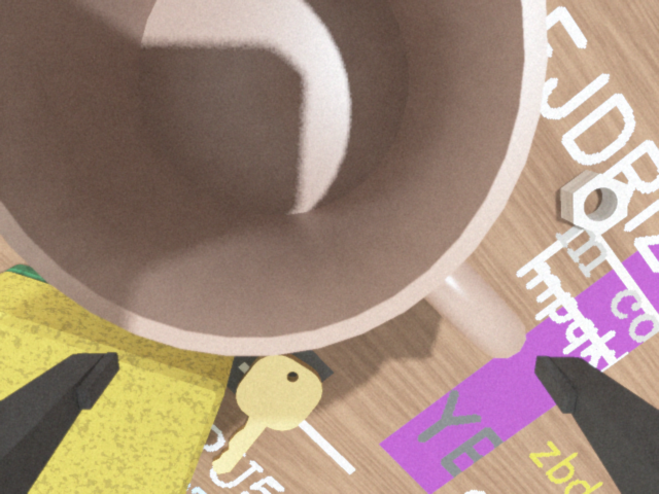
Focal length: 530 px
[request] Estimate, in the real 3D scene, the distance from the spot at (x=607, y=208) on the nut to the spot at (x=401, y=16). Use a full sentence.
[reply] A string stretched from the spot at (x=607, y=208) on the nut to the spot at (x=401, y=16) would measure 3.4 inches.
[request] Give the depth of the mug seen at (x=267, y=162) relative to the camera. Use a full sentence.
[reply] Seen from the camera, the mug seen at (x=267, y=162) lies at a depth of 6.1 inches.
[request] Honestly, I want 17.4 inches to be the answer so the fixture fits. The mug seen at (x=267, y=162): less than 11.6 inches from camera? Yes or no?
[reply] yes
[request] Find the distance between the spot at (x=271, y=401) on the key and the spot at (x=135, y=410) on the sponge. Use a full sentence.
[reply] As the crow flies, the spot at (x=271, y=401) on the key to the spot at (x=135, y=410) on the sponge is 1.9 inches.
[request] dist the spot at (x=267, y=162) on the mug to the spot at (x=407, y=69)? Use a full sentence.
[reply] The spot at (x=267, y=162) on the mug and the spot at (x=407, y=69) are 1.9 inches apart.
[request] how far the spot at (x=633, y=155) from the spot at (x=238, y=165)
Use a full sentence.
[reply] A string stretched from the spot at (x=633, y=155) to the spot at (x=238, y=165) would measure 4.7 inches.
